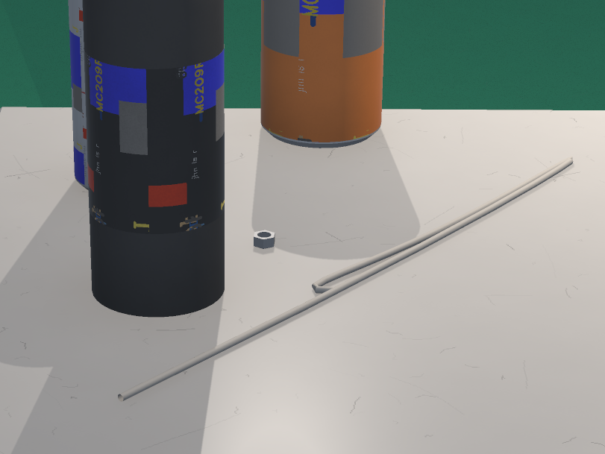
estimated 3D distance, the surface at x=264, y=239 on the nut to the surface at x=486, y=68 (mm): 2710
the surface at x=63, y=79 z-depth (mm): 3508
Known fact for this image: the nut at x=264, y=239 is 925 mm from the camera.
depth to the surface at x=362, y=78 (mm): 1035
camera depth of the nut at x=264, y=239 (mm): 925
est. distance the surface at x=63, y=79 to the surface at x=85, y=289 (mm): 2661
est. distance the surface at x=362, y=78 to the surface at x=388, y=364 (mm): 253
